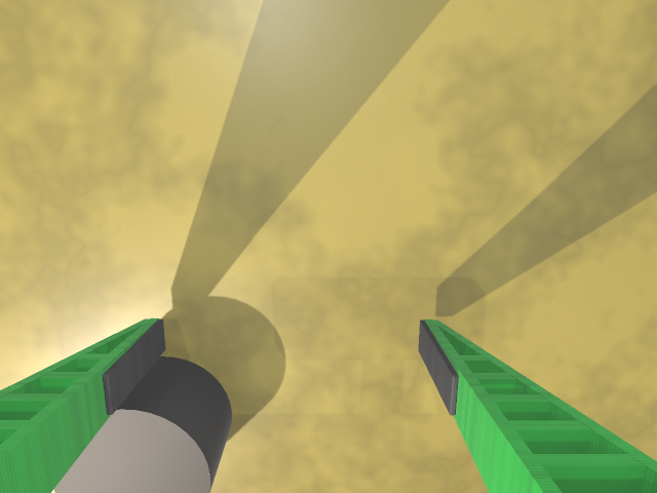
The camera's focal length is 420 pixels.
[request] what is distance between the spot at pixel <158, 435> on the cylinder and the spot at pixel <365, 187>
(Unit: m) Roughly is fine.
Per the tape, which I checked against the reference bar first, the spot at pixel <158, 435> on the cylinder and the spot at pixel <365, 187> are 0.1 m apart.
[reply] 0.1 m
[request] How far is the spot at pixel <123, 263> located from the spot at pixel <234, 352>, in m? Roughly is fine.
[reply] 0.05 m
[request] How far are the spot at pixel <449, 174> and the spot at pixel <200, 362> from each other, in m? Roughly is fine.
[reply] 0.11 m
